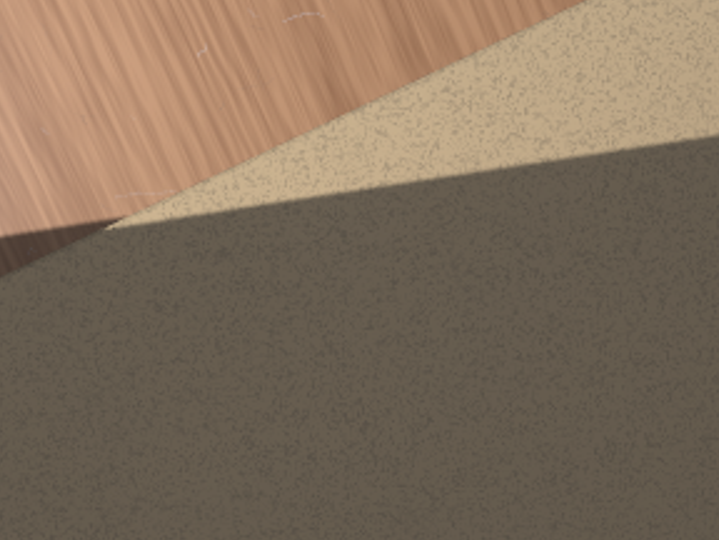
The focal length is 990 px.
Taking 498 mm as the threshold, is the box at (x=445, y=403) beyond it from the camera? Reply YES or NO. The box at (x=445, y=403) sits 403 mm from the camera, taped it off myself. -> NO.
